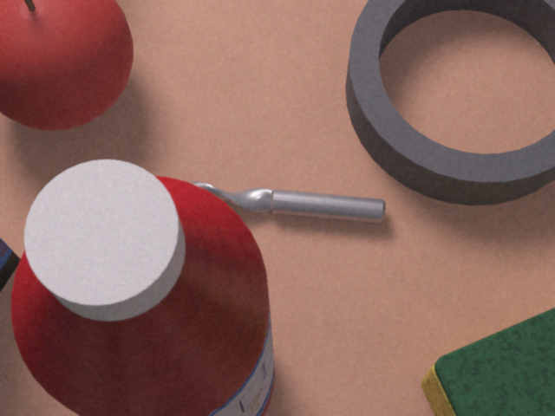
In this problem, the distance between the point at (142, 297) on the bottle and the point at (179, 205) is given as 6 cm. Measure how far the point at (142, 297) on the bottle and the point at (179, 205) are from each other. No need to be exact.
6 cm

